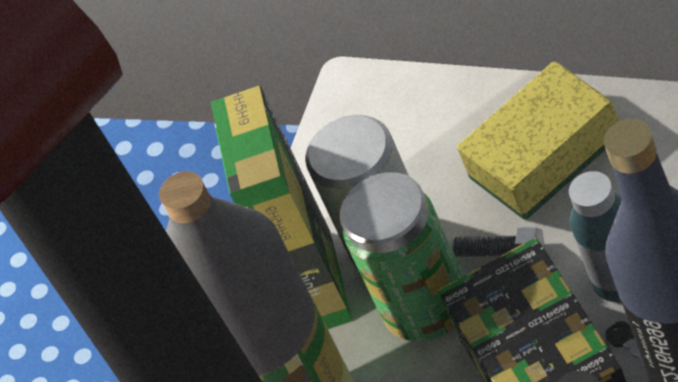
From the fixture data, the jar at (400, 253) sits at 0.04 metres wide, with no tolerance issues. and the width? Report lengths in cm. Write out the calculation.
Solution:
Physical span ≈ 4.0 cm (given)
There's nothing to calculate: the width is 4.0 cm.
